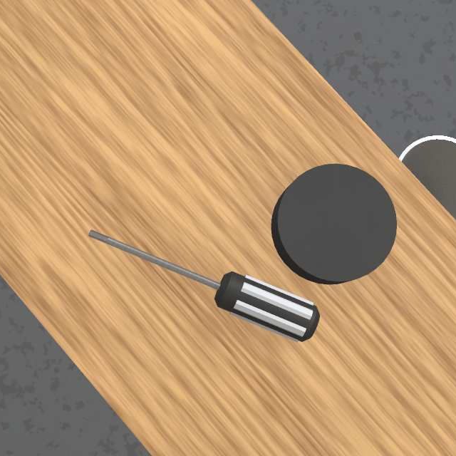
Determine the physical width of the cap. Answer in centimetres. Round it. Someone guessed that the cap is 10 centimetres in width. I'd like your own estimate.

6

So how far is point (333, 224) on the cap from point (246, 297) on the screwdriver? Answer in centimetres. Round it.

6

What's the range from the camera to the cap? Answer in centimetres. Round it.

39

